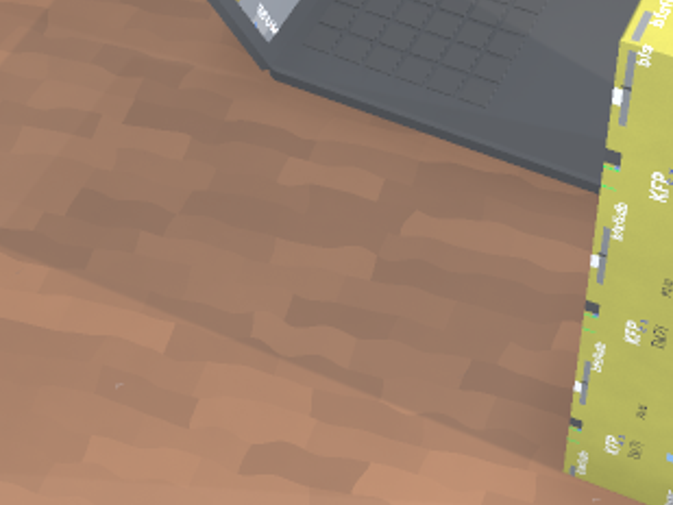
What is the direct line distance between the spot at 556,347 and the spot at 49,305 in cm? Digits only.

25.2

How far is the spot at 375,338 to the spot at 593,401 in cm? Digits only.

14.3

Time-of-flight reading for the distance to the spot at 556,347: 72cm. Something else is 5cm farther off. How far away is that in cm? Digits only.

77

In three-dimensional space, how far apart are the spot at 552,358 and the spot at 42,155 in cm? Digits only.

29.5

